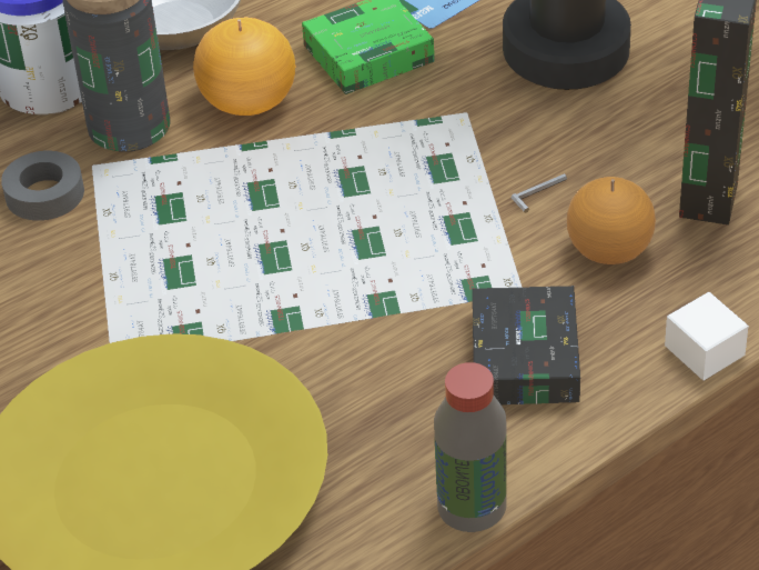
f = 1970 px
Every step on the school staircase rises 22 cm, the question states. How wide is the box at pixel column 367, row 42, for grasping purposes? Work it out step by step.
Distance: about 163.3 cm
Opposite edges: (317, 61), (419, 23)
Span in pixels = sqrt((419 - 317)^2 + (61 - 23)^2) = 109 px
True span = distance * span in pixels / focal length = 163.3 * 109 / 1970 = 9.0 cm
